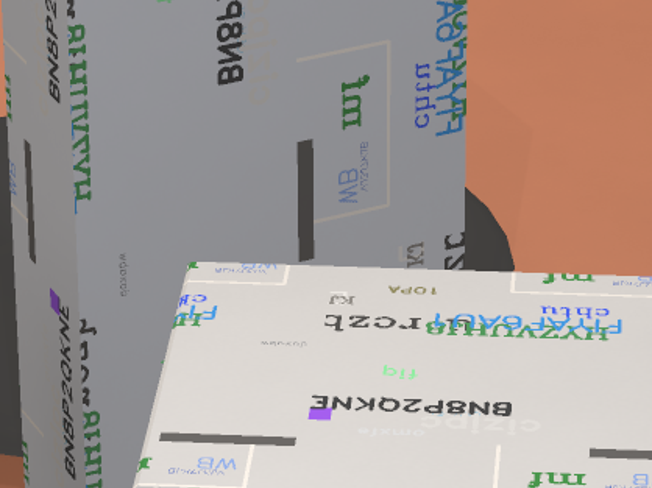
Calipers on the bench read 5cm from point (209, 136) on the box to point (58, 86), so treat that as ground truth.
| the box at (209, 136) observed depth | 116cm |
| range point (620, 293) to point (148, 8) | 35cm |
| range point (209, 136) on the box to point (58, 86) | 5cm |
